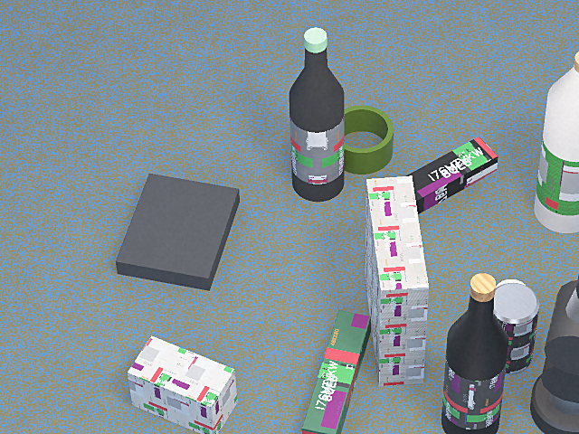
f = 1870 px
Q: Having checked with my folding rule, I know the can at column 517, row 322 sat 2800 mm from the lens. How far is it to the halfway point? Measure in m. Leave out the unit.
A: 1.4
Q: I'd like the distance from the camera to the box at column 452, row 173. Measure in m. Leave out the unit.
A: 3.11
